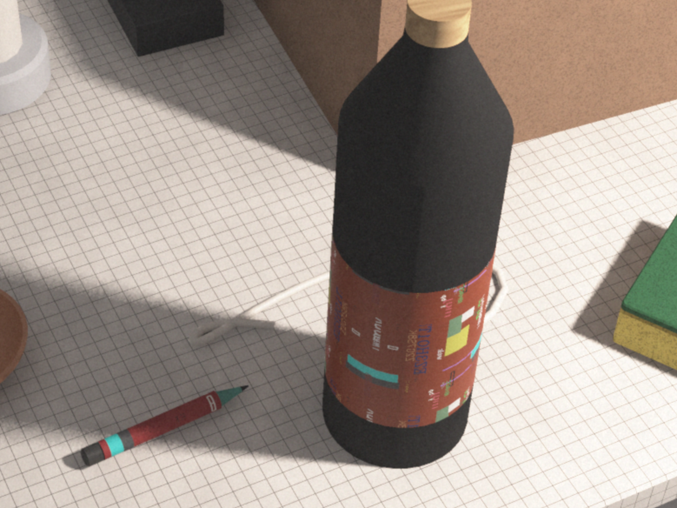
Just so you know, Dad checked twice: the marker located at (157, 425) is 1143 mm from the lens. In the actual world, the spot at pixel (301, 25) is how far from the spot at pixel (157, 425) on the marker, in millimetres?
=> 401
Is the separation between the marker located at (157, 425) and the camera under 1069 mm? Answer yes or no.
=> No.
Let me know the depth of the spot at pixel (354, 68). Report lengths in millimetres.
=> 1287
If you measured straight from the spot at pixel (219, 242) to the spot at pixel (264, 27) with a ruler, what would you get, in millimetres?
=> 264
